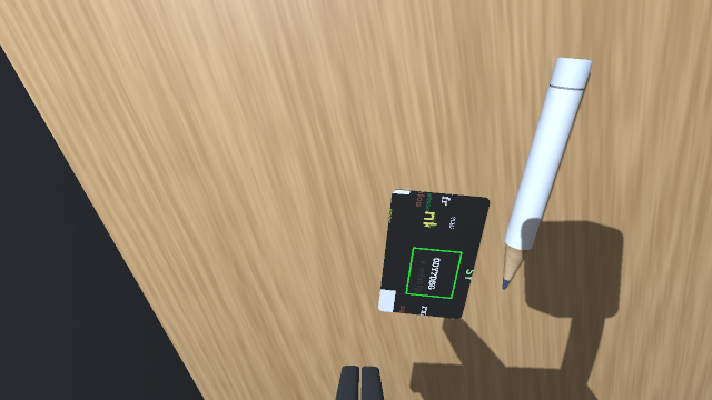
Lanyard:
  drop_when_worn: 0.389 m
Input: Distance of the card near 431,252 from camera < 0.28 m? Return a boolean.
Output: True
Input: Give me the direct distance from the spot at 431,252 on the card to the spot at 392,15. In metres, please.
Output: 0.129 m.
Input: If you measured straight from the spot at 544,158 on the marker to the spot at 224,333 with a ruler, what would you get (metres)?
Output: 0.231 m.
